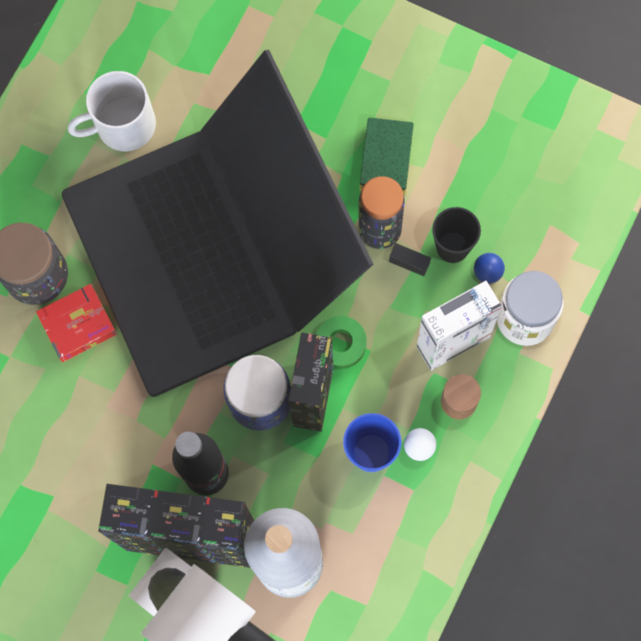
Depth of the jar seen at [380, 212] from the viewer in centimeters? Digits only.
194
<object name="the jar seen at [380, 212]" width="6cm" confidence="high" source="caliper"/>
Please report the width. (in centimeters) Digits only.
6
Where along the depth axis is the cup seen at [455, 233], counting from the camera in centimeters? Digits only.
214
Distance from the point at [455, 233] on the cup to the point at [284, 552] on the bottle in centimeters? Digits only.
61
